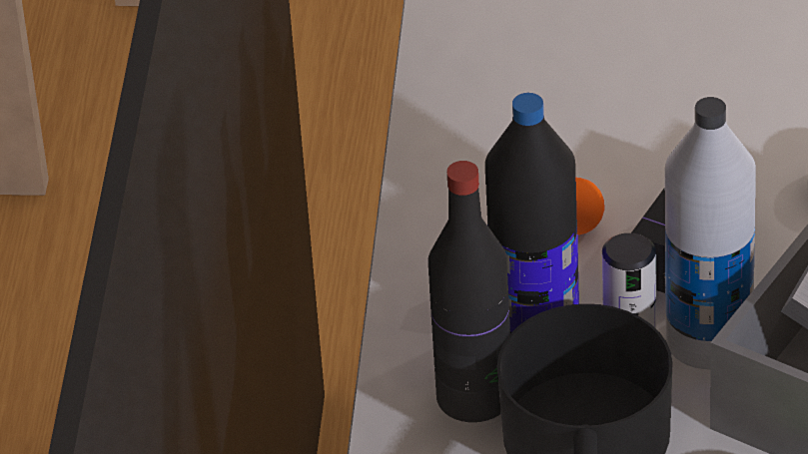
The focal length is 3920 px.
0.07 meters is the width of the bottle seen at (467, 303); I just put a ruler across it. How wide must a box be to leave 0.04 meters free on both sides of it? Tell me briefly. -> Going by the figure you gave, it's 0.15 meters.
